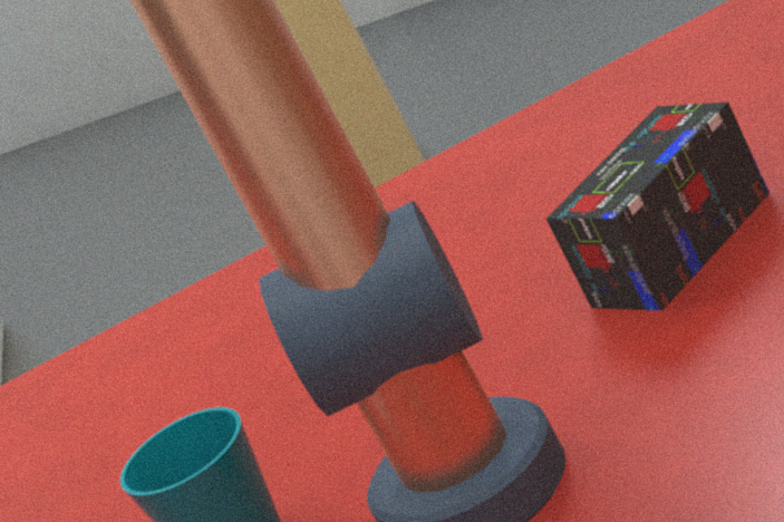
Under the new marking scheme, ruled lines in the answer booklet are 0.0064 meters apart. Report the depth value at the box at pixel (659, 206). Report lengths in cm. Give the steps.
Actual size ~ 15.1 cm
Edge pixels: (581, 287), (740, 127)
Size in the image = sqrt((740 - 581)**2 + (287 - 127)**2) = 226 px
Focal length ~ 2220 px
Depth = focal length * actual size / size in the image = 2220 * 15.1 / 226 = 148.3 cm
